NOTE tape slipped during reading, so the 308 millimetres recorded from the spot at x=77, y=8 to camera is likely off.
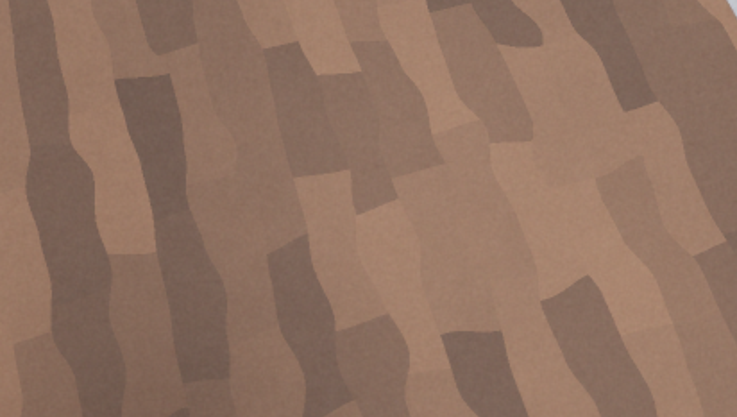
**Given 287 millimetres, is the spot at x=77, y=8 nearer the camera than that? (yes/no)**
yes

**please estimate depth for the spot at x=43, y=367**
about 194 millimetres

